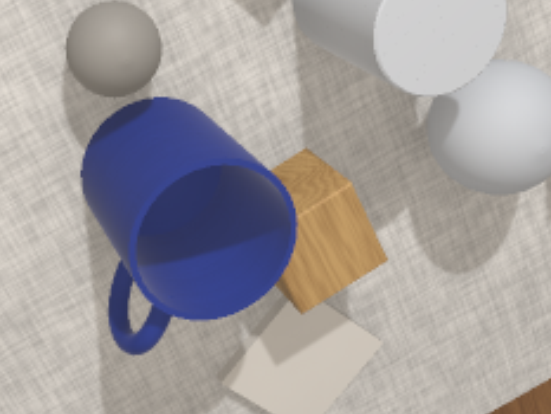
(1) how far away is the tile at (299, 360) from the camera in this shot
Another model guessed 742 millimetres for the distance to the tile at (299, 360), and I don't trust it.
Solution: Approx. 559 millimetres.
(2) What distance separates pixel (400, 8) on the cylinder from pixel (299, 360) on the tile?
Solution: Approx. 222 millimetres.
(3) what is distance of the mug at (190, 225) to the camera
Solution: Approx. 499 millimetres.
